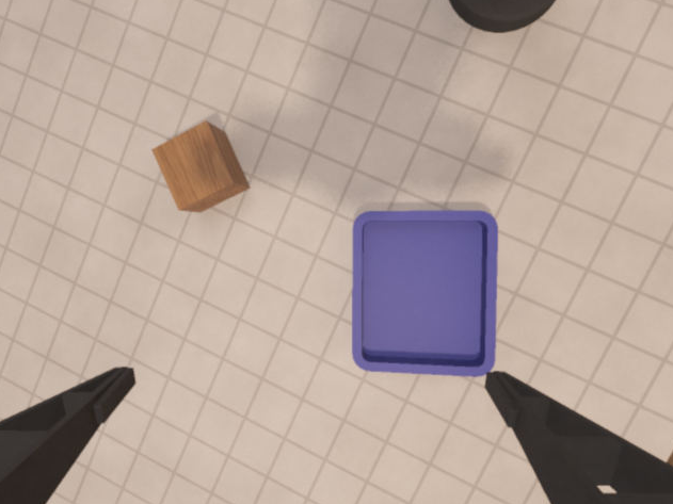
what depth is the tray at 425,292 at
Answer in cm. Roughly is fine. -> Roughly 31 cm.
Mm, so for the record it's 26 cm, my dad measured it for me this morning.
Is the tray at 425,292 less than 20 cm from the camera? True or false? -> False
